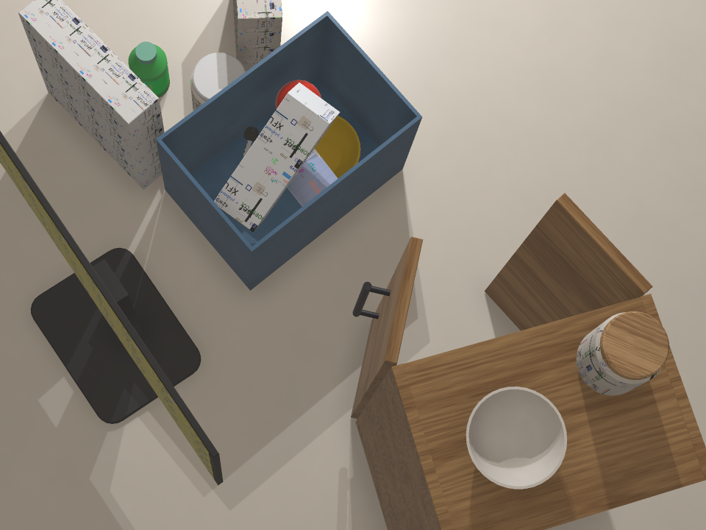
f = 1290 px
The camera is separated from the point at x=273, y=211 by 6.3 ft.
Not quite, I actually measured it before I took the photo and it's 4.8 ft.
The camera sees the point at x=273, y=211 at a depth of 4.8 ft.
